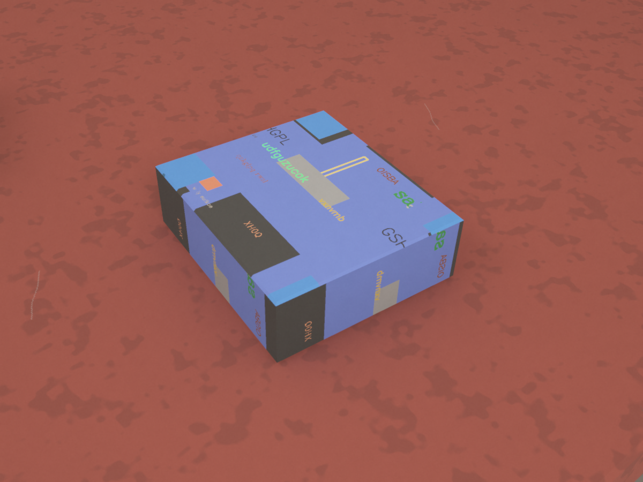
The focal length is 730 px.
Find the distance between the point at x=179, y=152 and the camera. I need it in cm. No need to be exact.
32 cm
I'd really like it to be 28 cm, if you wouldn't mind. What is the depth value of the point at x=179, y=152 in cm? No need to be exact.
32 cm
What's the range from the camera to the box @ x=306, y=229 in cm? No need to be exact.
24 cm
